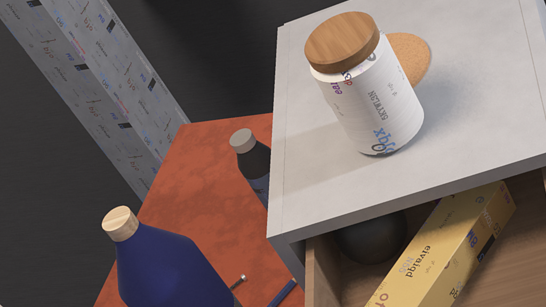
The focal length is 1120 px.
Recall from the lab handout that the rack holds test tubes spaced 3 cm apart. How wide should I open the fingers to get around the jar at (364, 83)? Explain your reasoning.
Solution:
Distance: about 94.1 cm
Endpoints: (328, 101), (400, 64)
Size in the image = sqrt((400 - 328)^2 + (101 - 64)^2) = 81 px
True size = distance * size in the image / focal length = 94.1 * 81 / 1120 = 6.8 cm
